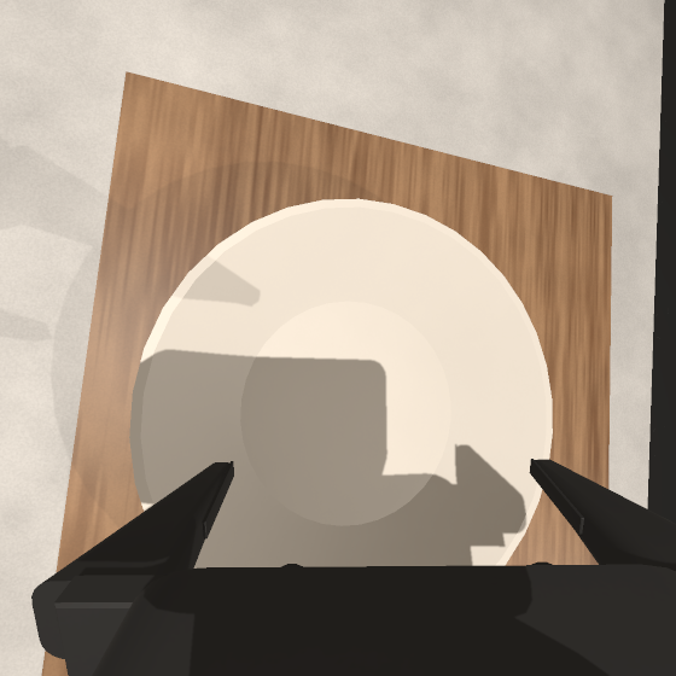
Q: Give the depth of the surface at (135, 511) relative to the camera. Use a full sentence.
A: Relative to the camera, the surface at (135, 511) sits at a depth of 0.149m.
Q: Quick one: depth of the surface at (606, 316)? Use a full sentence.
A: The range from the camera to the surface at (606, 316) is 0.217m.
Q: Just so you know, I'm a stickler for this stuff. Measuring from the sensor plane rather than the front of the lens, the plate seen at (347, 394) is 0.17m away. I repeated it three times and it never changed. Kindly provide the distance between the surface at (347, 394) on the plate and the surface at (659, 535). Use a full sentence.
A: The direct distance between the surface at (347, 394) on the plate and the surface at (659, 535) works out to 0.107m.
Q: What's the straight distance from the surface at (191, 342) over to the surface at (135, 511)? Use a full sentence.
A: The 3D distance between the surface at (191, 342) and the surface at (135, 511) comes to 0.061m.
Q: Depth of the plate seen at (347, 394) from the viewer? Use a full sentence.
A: The plate seen at (347, 394) has a depth from the camera of 0.17m.
